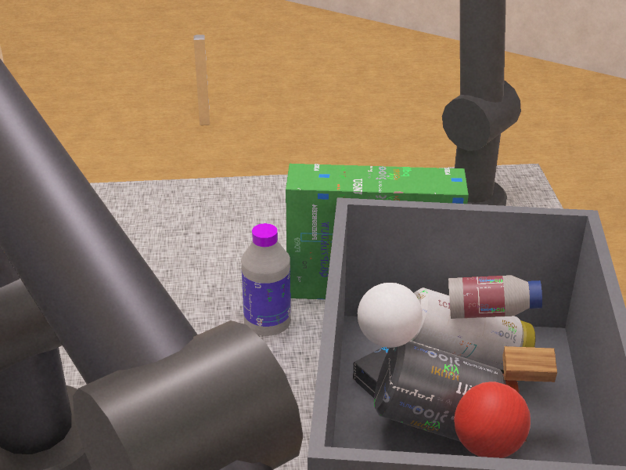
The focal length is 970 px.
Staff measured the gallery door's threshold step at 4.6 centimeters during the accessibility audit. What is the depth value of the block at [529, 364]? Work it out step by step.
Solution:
Real span ≈ 5.4 cm
Opposite edges: (503, 363), (555, 365)
Apparent span = √((555 - 503)² + (365 - 363)²) = 52 px
Distance = focal length × real span / apparent span = 970 × 5.4 / 52 = 100.7 cm
